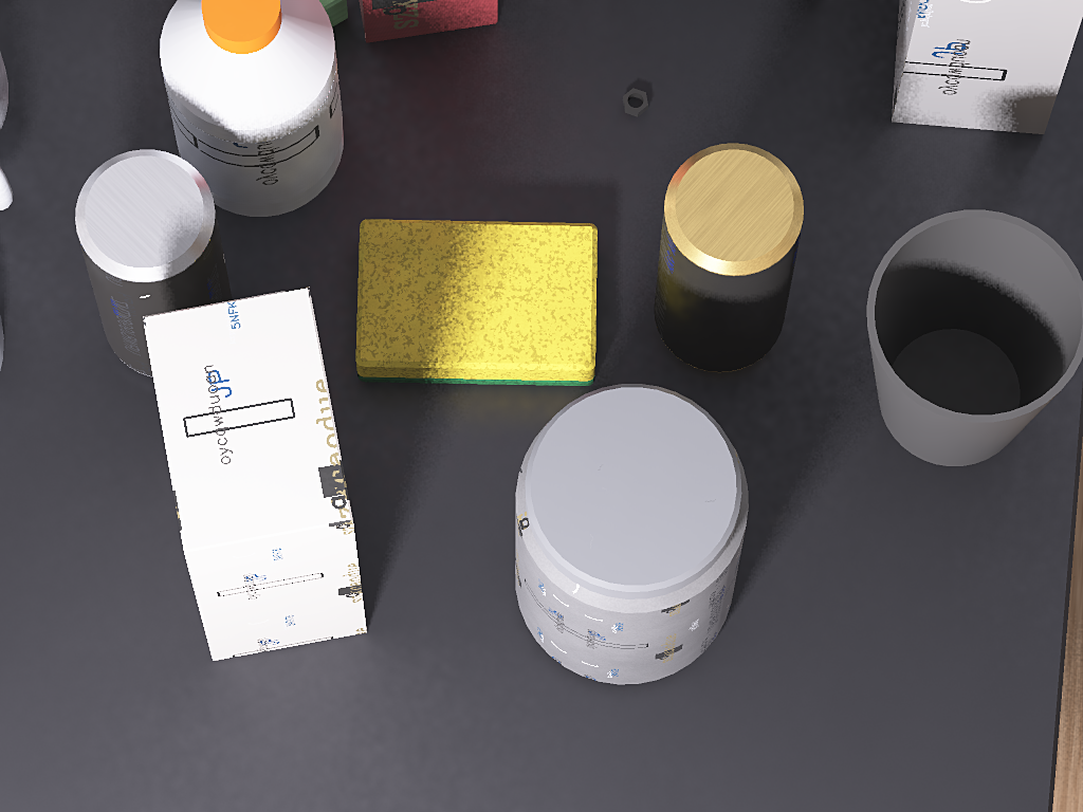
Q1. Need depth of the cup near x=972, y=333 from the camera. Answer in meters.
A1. 1.86 meters

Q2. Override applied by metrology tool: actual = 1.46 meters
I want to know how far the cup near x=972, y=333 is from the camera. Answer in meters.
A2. 1.46 meters

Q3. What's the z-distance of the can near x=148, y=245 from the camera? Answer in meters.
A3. 1.36 meters

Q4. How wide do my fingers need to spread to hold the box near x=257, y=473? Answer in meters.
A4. 0.05 meters

